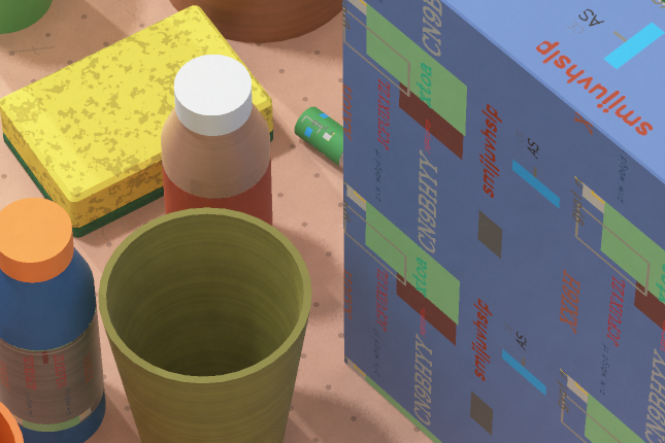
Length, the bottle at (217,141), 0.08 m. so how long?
You said it's 0.08 m.
